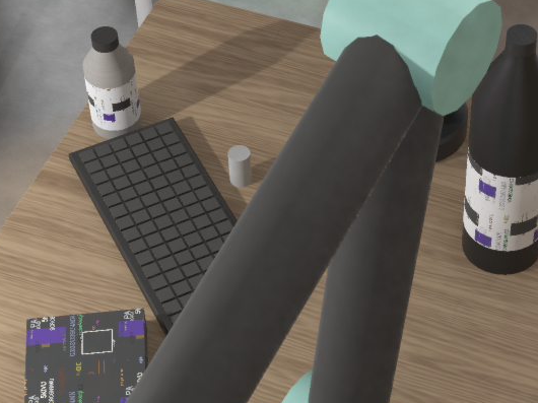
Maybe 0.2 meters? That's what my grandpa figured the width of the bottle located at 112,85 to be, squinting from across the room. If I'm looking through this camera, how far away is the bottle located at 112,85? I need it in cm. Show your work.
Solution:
Actual span ~ 5.5 cm
Edges: (87, 85), (135, 78)
Apparent span = sqrt((135 - 87)**2 + (85 - 78)**2) = 49 px
Focal length ~ 1640 px
Distance from the camera = focal length * actual span / apparent span = 1640 * 5.5 / 49 = 184.1 cm
